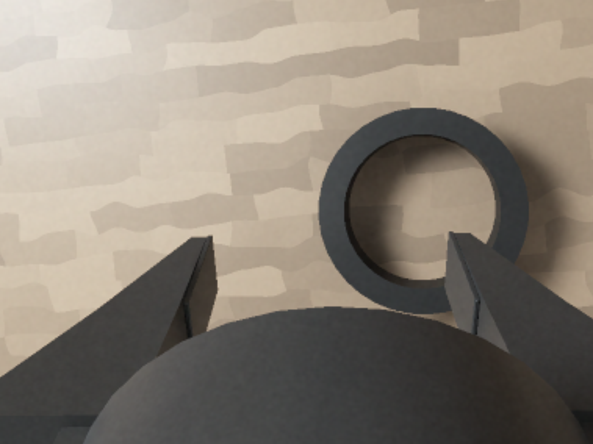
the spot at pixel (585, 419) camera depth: 99 millimeters.
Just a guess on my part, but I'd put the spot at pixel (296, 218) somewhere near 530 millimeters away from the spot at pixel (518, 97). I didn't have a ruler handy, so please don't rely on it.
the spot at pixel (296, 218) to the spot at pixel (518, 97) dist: 131 millimeters.
